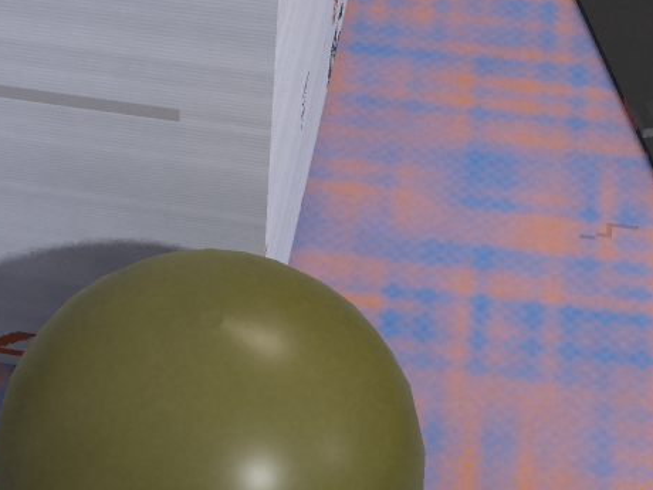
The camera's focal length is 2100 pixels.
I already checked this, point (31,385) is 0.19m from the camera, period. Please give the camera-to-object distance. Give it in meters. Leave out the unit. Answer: 0.19
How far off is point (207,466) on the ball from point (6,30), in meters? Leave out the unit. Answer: 0.048
